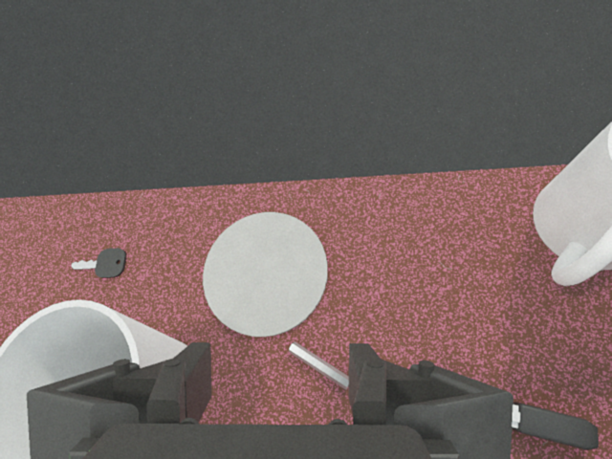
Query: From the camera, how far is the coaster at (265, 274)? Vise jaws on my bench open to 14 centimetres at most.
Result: 26.7 centimetres
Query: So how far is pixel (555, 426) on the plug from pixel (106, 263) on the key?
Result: 32.5 centimetres
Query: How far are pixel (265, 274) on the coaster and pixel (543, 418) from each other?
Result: 19.1 centimetres
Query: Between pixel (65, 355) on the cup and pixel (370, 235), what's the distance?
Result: 20.8 centimetres
